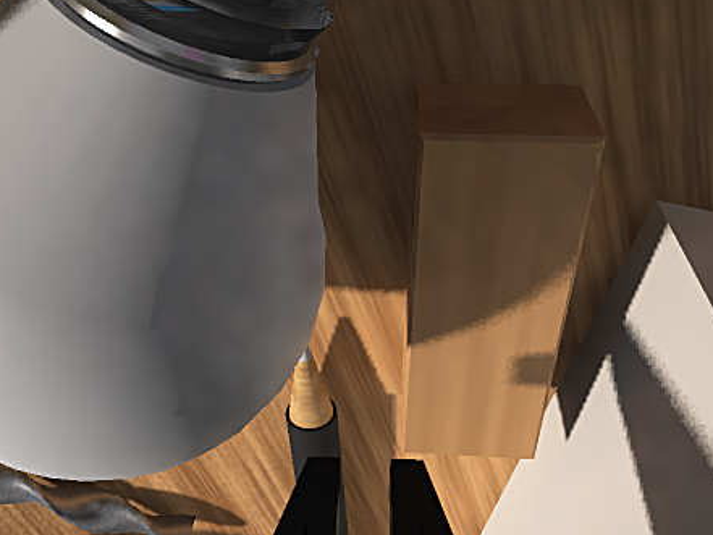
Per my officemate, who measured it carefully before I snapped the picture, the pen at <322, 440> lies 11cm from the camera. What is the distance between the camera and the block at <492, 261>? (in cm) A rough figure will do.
8cm
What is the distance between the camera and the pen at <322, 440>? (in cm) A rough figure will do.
11cm
